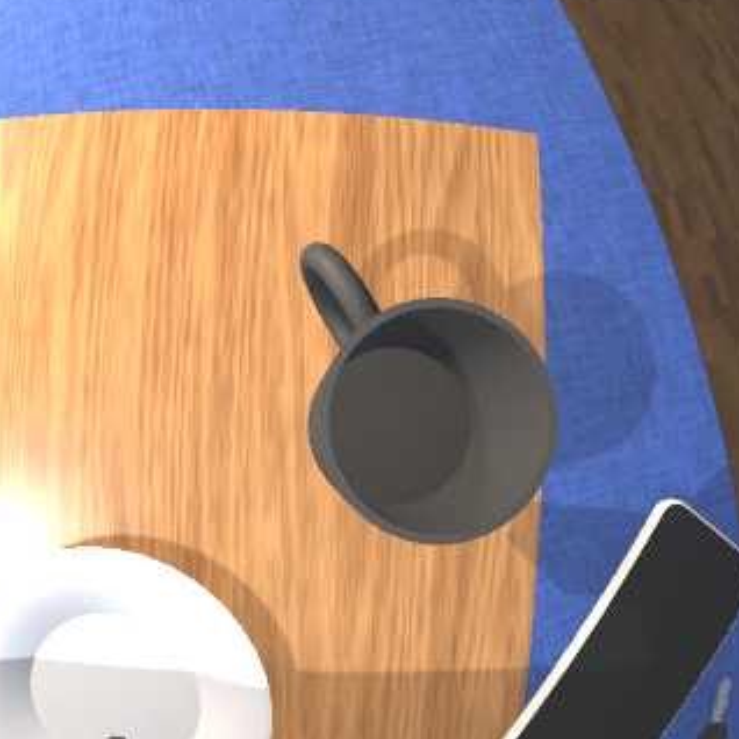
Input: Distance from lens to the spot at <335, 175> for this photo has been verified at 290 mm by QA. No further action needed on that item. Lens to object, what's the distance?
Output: 290 mm.
